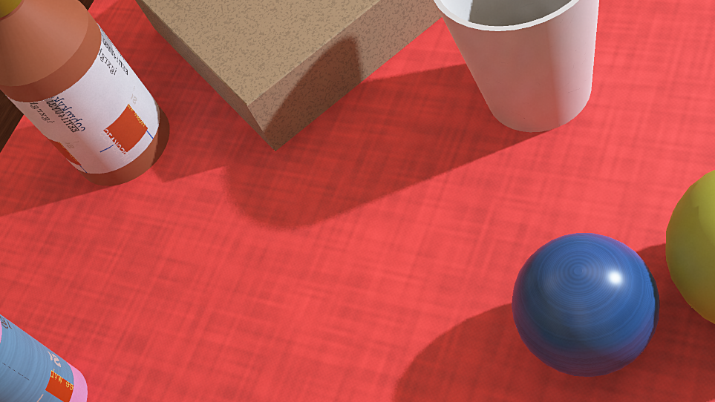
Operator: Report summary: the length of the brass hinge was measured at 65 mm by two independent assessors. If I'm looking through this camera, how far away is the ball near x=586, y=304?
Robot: 405 mm
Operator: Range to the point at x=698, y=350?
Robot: 445 mm
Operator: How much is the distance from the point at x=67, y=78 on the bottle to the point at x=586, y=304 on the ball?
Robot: 320 mm
